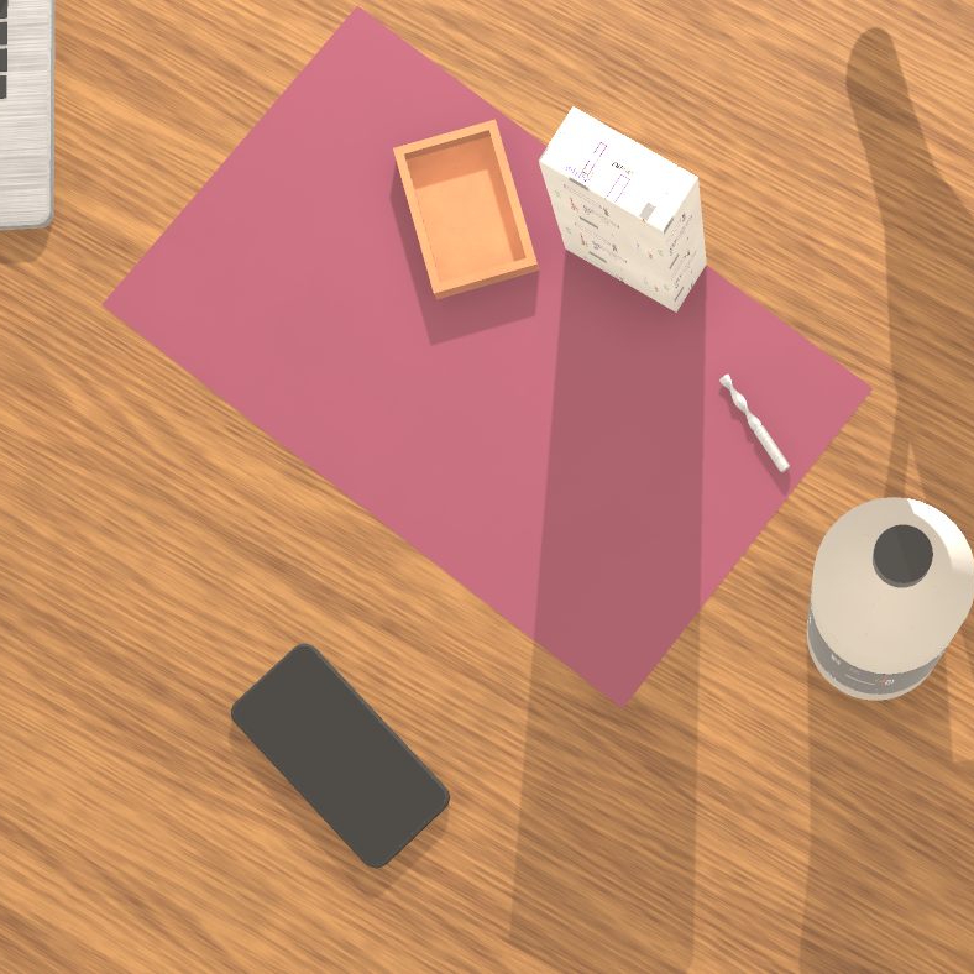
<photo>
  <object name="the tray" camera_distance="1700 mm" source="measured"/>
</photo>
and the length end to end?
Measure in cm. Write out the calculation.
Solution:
Depth ≈ 170.0 cm (from the question)
Opposite edges: (444, 133), (487, 284)
Apparent size = sqrt((487 - 444)^2 + (284 - 133)^2) = 157 px
Focal length ≈ 2220 px
Physical size = depth * apparent size / focal length = 170.0 * 157 / 2220 = 12.0 cm
